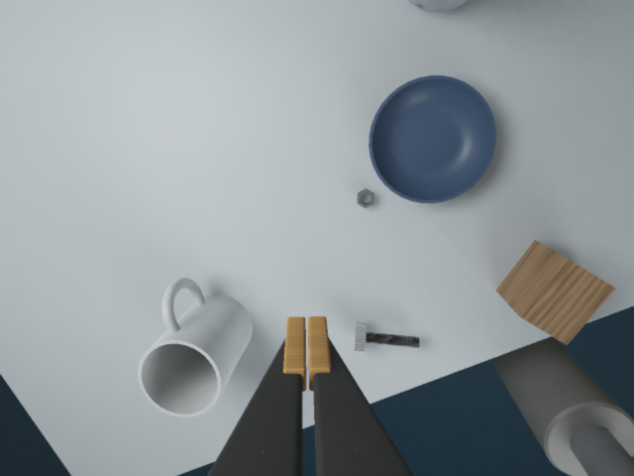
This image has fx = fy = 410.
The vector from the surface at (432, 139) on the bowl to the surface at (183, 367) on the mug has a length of 32.6 cm.
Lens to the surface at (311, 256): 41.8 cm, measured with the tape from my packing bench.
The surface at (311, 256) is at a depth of 41.8 cm.
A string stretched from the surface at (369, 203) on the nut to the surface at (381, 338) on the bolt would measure 13.6 cm.
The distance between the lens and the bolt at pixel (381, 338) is 41.3 cm.
